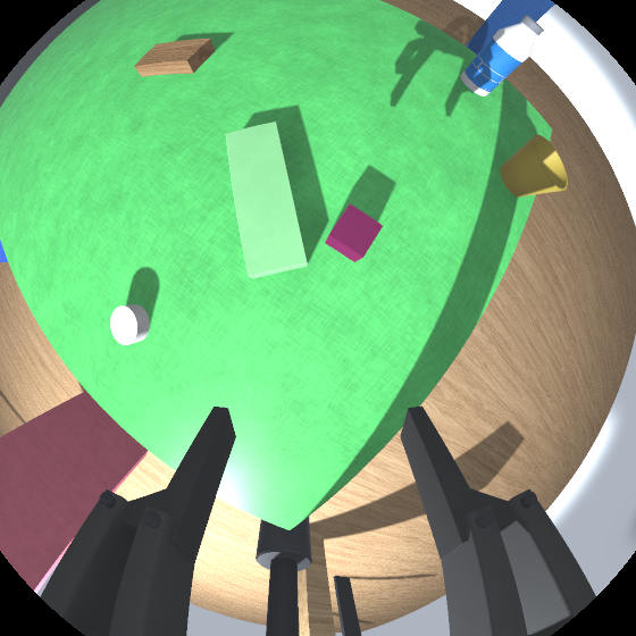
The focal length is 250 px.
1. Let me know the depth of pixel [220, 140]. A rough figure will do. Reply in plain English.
Its depth is about 0.2 m.
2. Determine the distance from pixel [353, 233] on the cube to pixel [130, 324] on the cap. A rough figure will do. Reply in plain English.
Approximately 0.23 m.
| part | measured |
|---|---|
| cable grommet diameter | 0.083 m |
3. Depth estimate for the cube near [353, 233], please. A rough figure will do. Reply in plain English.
Depth: 0.19 m.
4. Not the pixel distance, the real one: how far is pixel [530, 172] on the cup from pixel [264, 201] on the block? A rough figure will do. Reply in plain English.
approx 0.31 m
